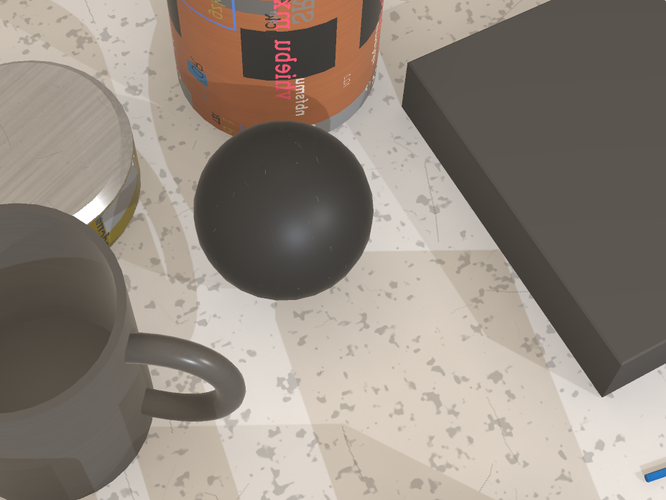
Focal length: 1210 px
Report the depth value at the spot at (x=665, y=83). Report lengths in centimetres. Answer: 48.5 cm
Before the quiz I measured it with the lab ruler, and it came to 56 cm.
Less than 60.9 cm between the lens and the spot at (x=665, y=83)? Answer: yes
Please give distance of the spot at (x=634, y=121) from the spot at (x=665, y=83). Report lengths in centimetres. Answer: 2.8 cm
